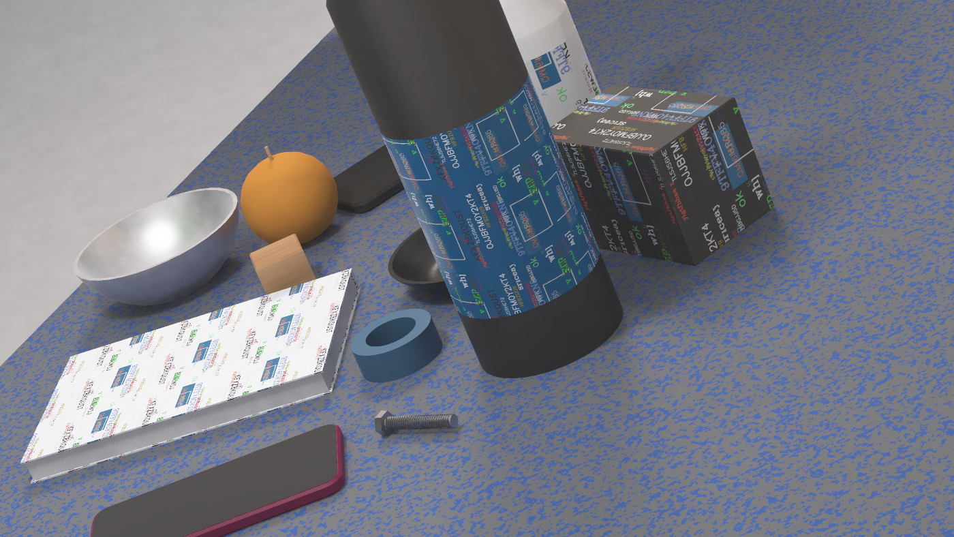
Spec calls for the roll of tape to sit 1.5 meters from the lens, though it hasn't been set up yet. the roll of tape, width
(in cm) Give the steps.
Depth ≈ 150.9 cm
Endpoints: (358, 363), (435, 328)
Size in the image = √((435 − 358)² + (363 − 328)²) = 85 px
Focal length ≈ 2570 px
Real size = depth × size in the image ÷ focal length = 150.9 × 85 ÷ 2570 = 5.0 cm
